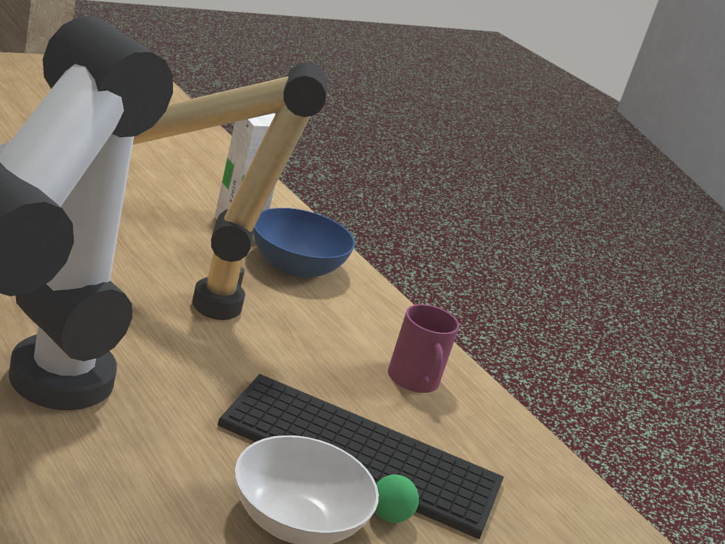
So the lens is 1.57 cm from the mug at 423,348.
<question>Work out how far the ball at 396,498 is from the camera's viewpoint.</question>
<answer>1.3 m</answer>
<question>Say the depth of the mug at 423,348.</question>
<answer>I think there's been a mix-up: it looks like 1.57 m, not 1.57 cm.</answer>
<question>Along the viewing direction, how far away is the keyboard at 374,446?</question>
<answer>1.43 m</answer>
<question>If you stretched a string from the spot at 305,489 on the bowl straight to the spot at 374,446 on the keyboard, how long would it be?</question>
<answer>0.13 m</answer>
